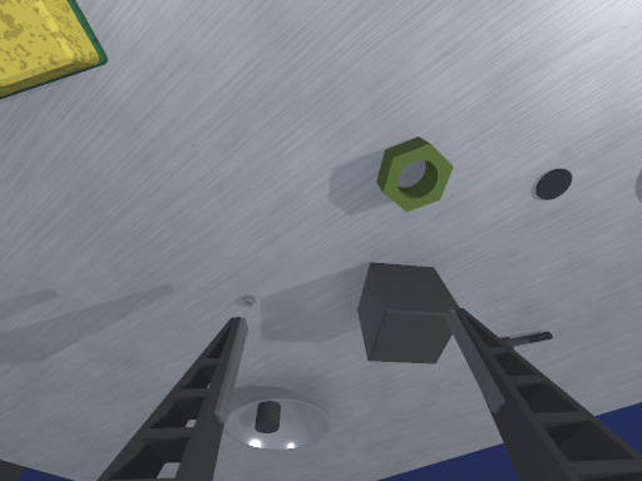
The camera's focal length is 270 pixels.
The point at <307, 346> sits 0.28 m from the camera.
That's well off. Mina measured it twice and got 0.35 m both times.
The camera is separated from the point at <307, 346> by 0.35 m.
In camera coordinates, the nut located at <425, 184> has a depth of 0.225 m.
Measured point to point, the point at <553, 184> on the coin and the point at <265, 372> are 0.394 m apart.
